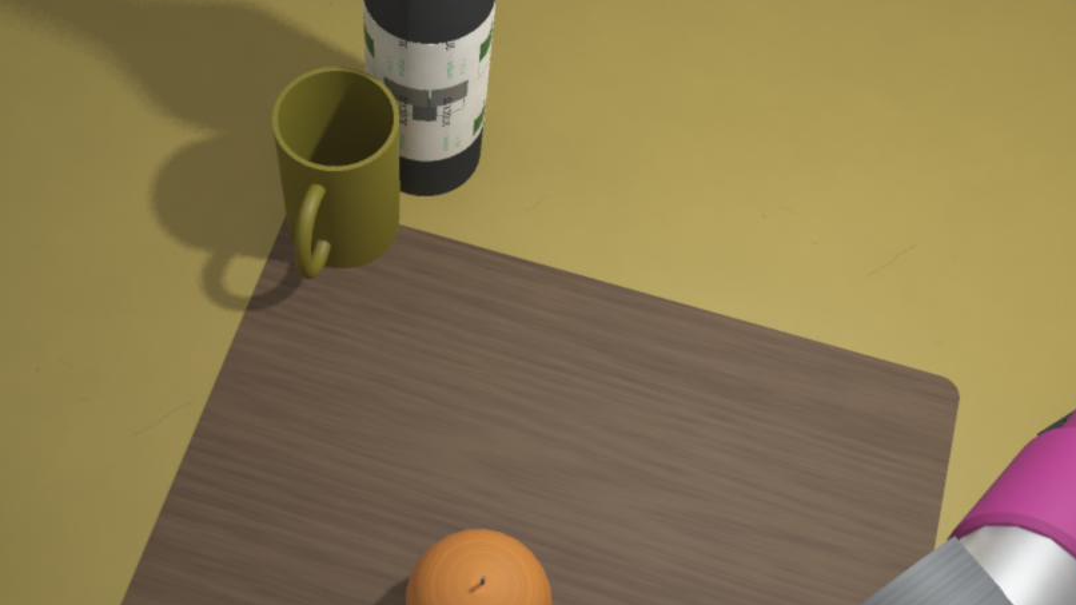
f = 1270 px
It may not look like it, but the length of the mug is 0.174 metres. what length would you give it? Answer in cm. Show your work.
Real size ≈ 17.4 cm, as given
No estimate is needed, so the answer is 17.4 cm.
